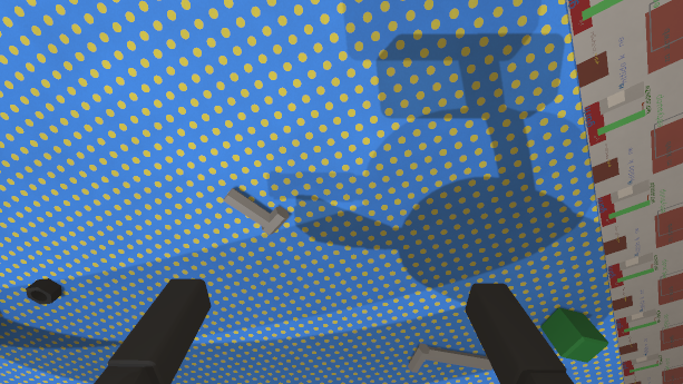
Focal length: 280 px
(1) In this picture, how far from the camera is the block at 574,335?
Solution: 7.6 inches
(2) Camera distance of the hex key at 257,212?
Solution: 6.5 inches
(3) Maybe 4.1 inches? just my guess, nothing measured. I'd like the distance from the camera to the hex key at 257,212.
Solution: 6.5 inches
